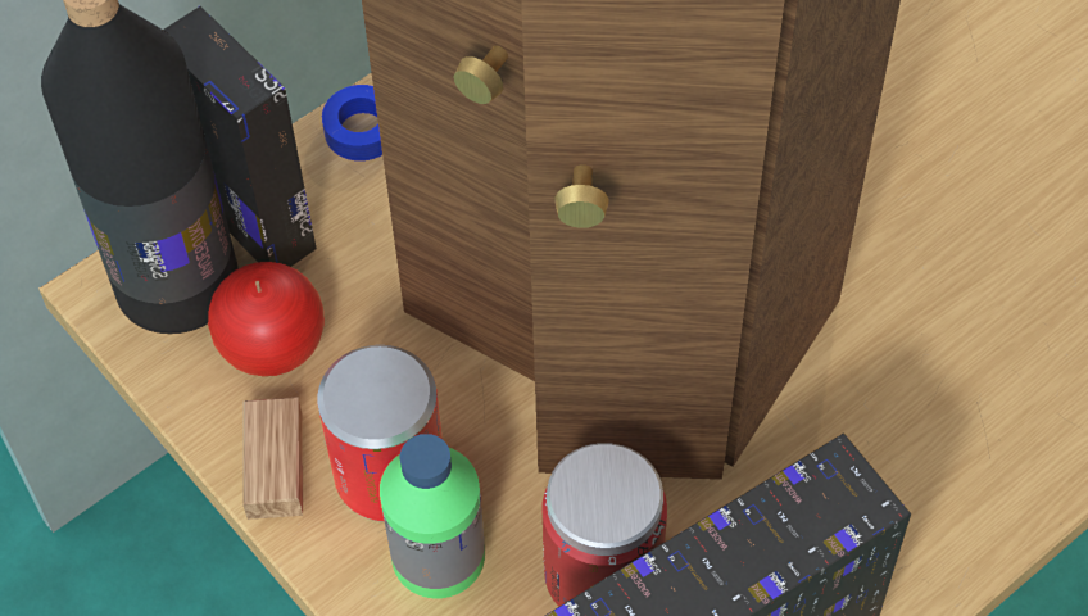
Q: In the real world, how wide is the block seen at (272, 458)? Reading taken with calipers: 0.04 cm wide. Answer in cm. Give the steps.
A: 0.04 cm can't be right, so I'll go by the picture.
Depth ≈ 134.3 cm
Edge pixels: (243, 458), (302, 458)
Span in pixels = 302 - 243 = 59 px
Focal length ≈ 2050 px
True span = depth * span in pixels / focal length = 134.3 * 59 / 2050 = 3.9 cm
